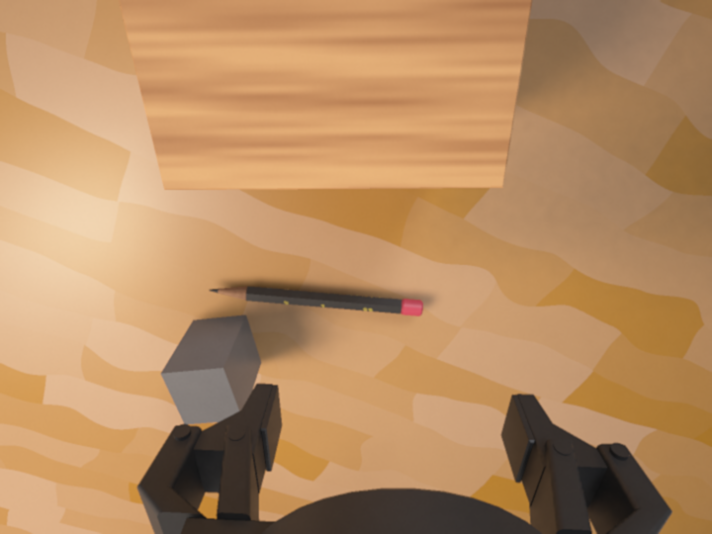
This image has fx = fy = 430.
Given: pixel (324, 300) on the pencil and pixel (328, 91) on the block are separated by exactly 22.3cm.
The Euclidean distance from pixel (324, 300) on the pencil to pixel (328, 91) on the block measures 22.3cm.
